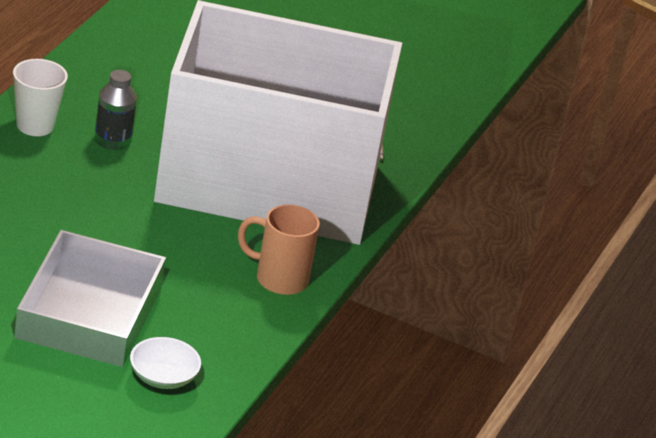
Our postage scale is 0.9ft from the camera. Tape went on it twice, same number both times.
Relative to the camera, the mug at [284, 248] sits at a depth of 11.4ft.
